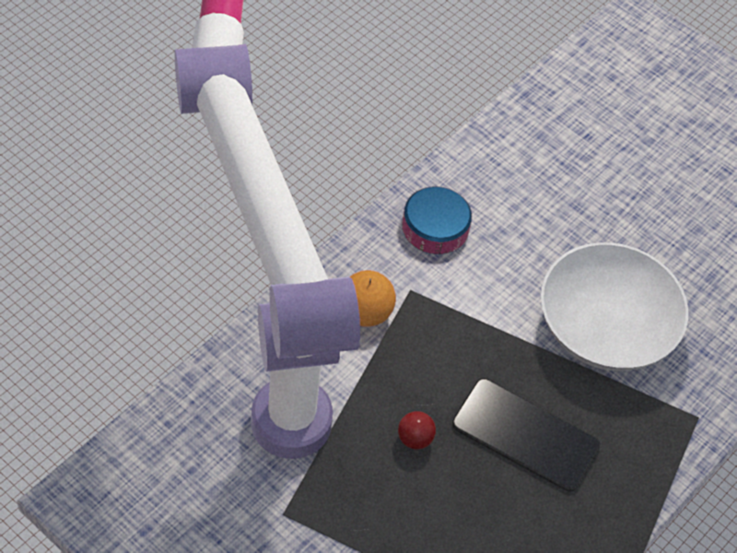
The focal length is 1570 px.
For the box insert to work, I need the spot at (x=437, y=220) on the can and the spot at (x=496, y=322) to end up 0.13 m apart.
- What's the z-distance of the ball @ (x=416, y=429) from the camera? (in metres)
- Approximately 1.75 m.
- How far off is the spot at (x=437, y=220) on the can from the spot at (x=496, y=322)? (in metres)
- Approximately 0.15 m.
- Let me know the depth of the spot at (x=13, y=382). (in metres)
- Approximately 2.53 m.
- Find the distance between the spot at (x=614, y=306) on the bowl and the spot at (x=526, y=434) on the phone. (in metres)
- Approximately 0.22 m.
